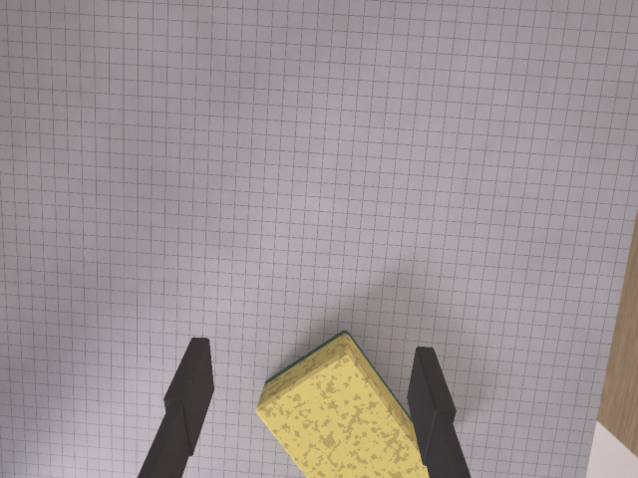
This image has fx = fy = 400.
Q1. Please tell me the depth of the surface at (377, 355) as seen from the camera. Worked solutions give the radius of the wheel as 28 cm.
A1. ~27 cm

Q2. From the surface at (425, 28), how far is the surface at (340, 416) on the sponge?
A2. ~24 cm

